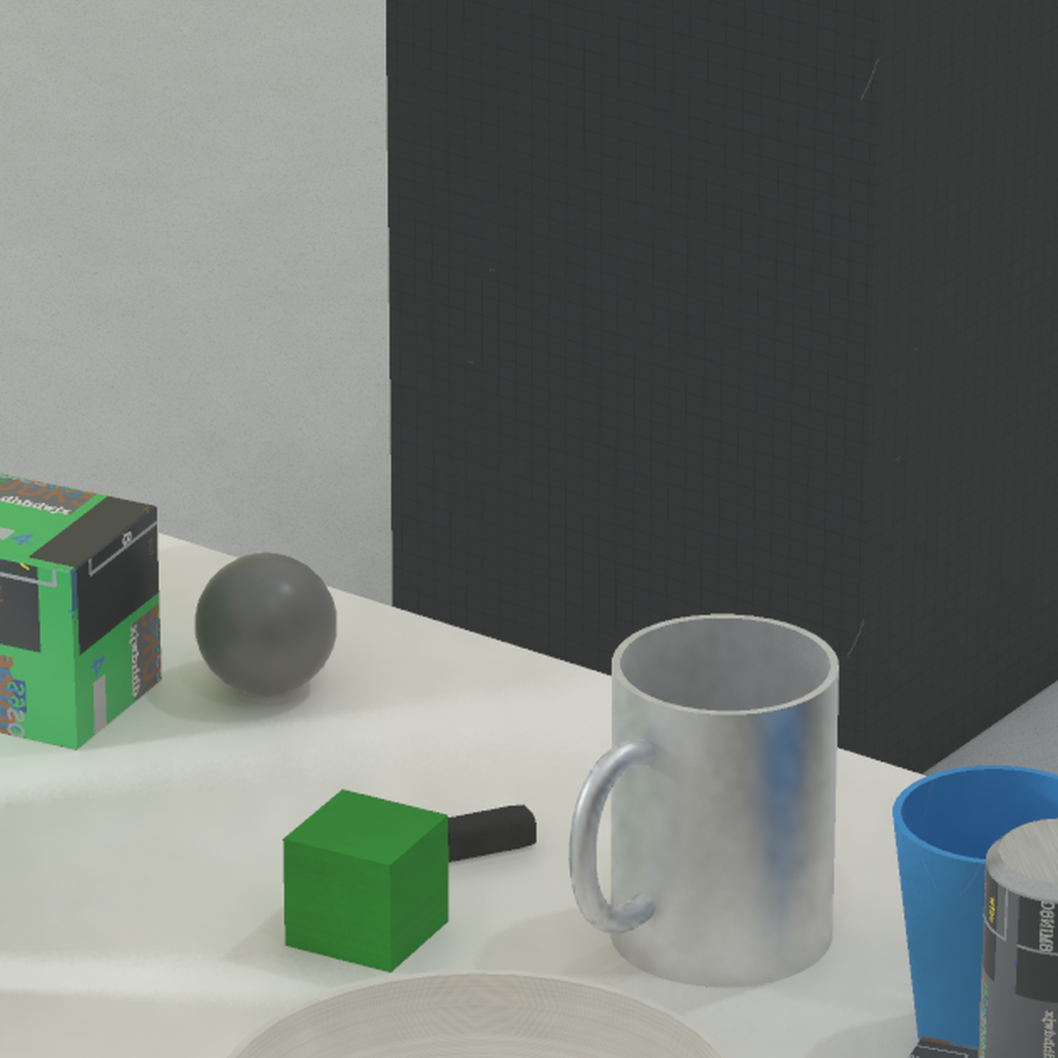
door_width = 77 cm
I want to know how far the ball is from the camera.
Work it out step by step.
Physical size ~ 5.5 cm
Edges: (196, 624), (336, 624)
Apparent size = 336 - 196 = 140 px
Focal length ~ 6270 px
Distance = focal length * physical size / apparent size = 6270 * 5.5 / 140 = 246.3 cm
